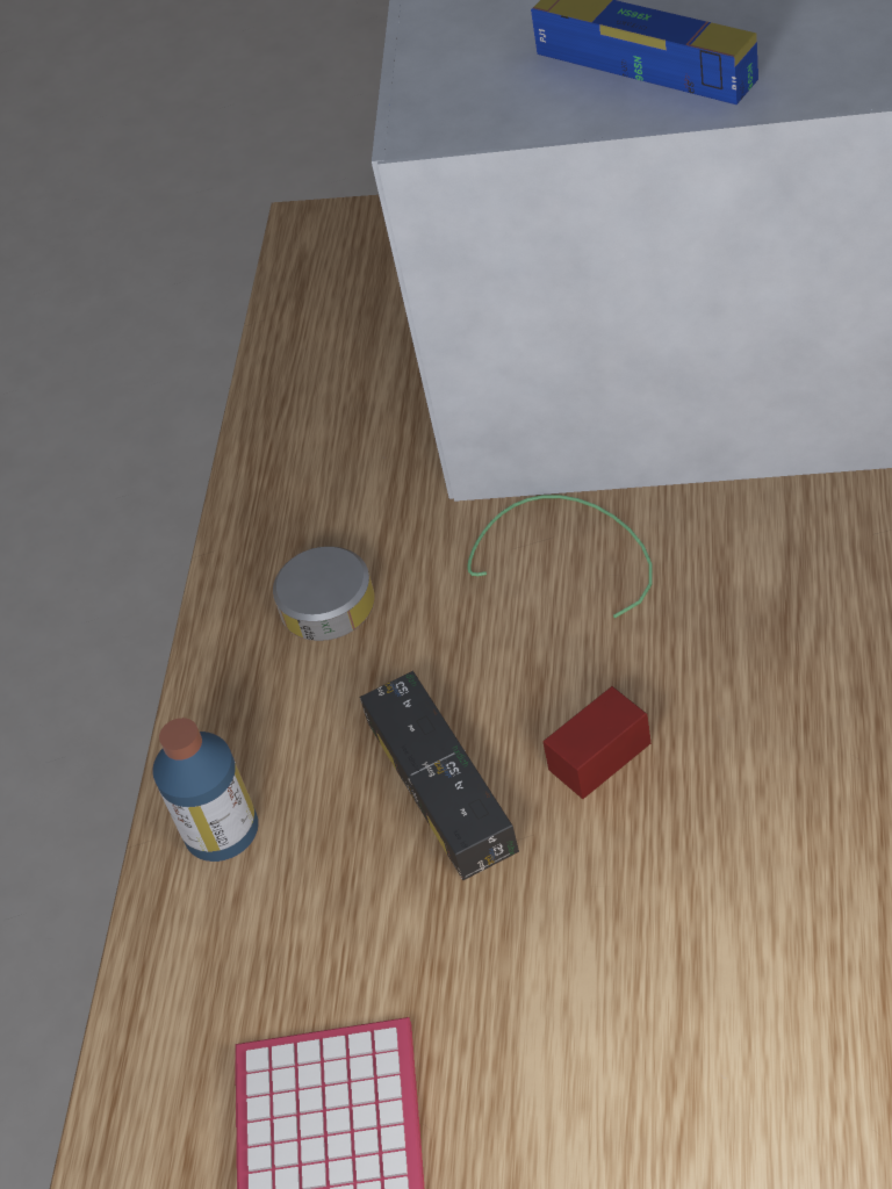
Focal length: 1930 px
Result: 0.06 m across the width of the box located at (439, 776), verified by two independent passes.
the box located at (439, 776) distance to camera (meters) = 1.71
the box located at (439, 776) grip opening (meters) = 0.06
